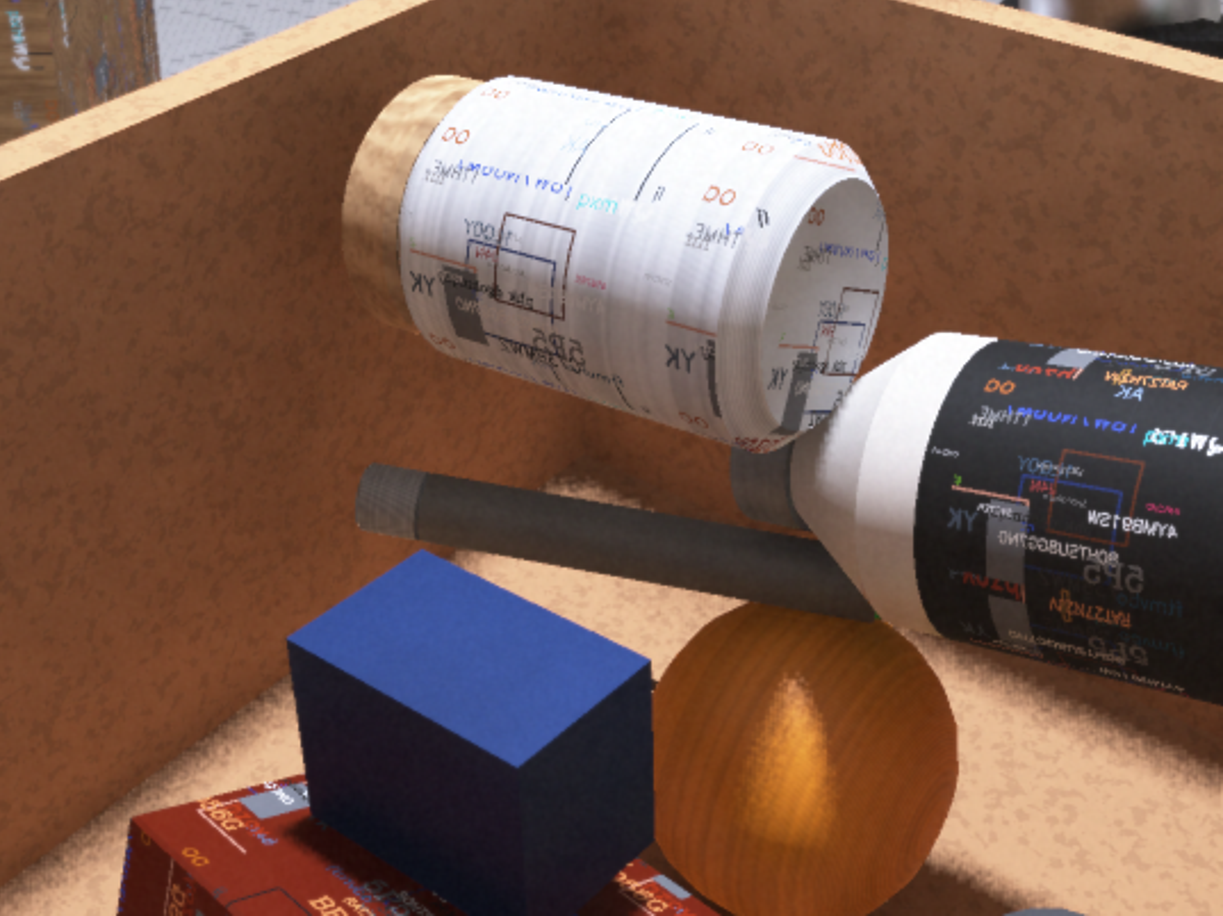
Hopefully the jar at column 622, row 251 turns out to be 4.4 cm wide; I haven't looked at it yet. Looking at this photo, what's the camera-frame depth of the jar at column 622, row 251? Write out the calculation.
Real span: about 5.8 cm
Opposite edges: (583, 396), (641, 103)
Apparent span = sqrt((641 - 583)^2 + (396 - 103)^2) = 299 px
Focal length: about 1800 px
Depth = focal length * real span / apparent span = 1800 * 5.8 / 299 = 34.9 cm
